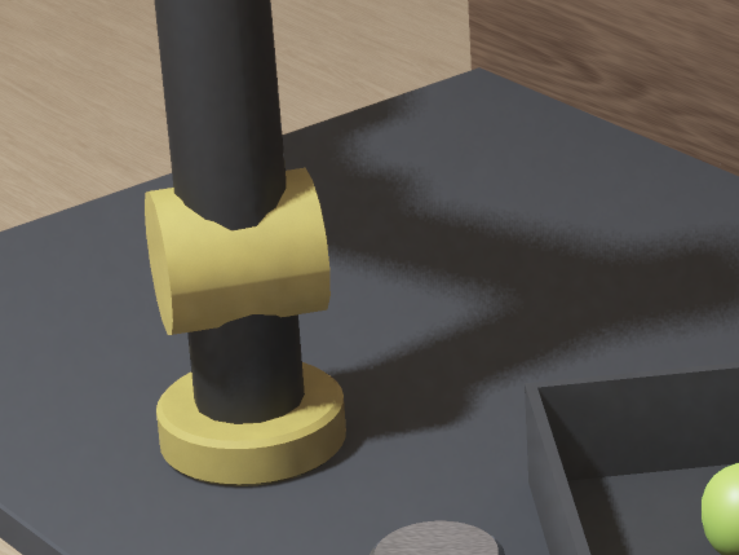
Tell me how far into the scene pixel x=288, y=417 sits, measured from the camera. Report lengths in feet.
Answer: 6 feet.
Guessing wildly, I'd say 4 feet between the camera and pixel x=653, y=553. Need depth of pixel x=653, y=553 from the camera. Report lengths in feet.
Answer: 6 feet.
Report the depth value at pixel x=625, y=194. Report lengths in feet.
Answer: 8 feet.
